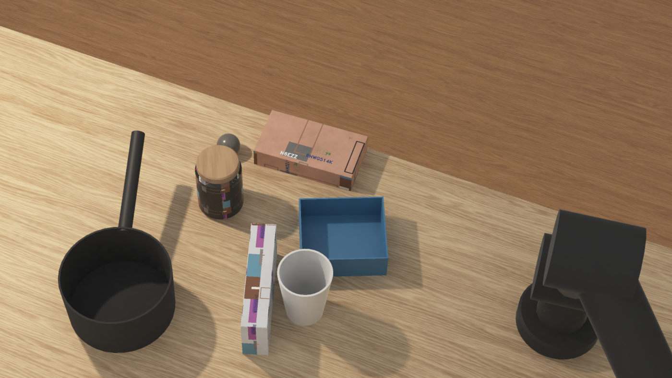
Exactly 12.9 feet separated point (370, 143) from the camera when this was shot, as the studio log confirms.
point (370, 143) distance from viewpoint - 12.9 feet
